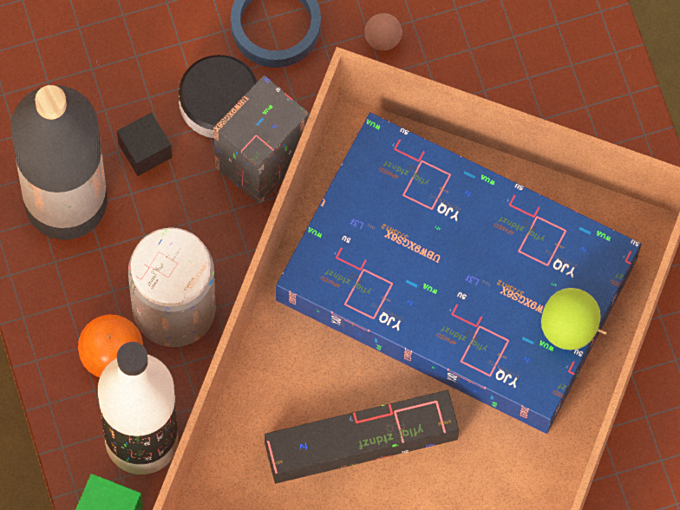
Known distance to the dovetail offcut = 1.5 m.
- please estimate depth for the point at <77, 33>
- I'd say 4.54 m.
